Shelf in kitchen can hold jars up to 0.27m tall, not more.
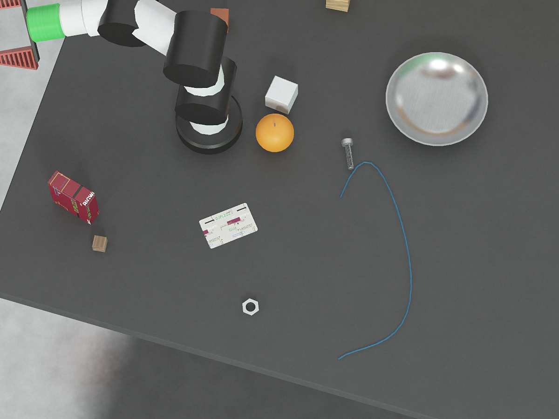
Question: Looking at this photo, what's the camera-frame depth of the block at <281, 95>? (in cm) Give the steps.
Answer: True span ~ 4.8 cm
Edge pixels: (268, 89), (294, 100)
Span in the image = sqrt((294 - 268)**2 + (100 - 89)**2) = 28 px
Focal length ~ 2010 px
Depth = focal length * true span / span in the image = 2010 * 4.8 / 28 = 344.6 cm
